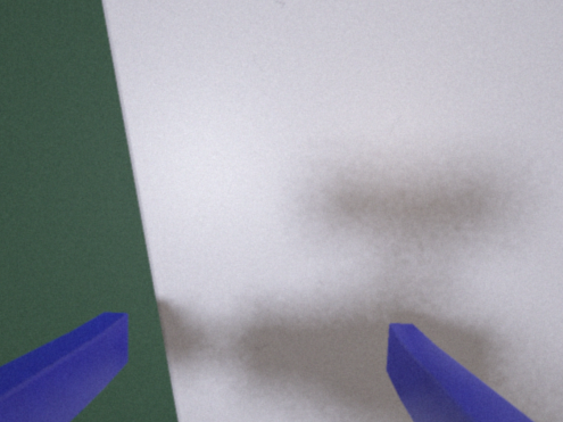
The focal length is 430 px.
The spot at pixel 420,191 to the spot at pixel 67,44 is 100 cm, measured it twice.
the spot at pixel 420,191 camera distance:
15 cm
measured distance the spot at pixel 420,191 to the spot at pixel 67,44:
100 cm
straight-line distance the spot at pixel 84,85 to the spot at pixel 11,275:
45 cm
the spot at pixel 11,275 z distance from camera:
98 cm
